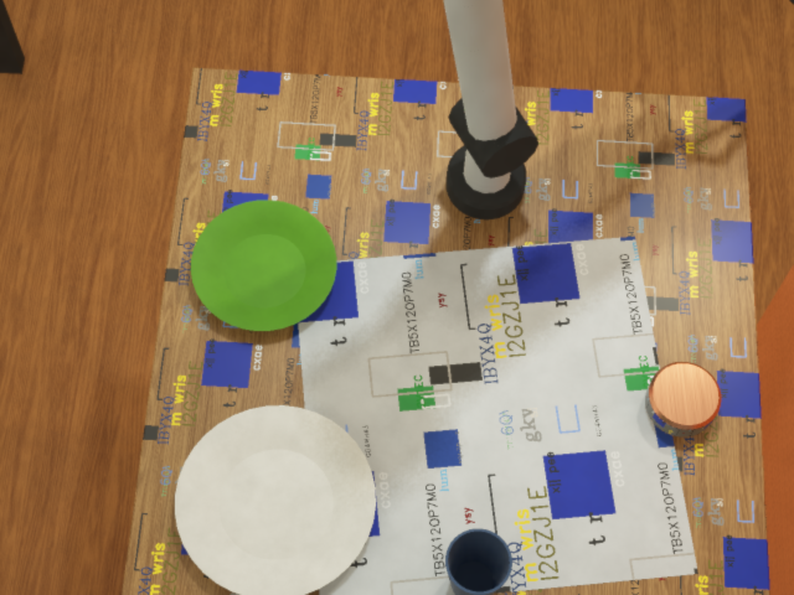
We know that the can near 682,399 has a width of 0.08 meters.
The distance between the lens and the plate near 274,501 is 1.6 meters.
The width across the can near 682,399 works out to 0.08 meters.
